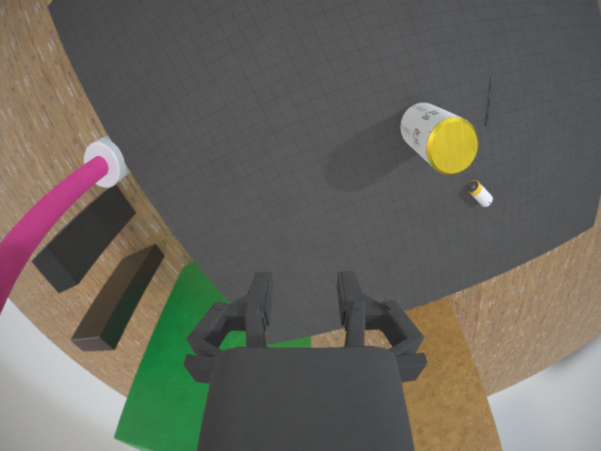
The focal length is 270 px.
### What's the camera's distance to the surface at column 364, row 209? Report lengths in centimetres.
approx. 45.7 centimetres

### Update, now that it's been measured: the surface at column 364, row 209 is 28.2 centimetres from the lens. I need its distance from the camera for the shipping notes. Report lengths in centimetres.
28.2 centimetres

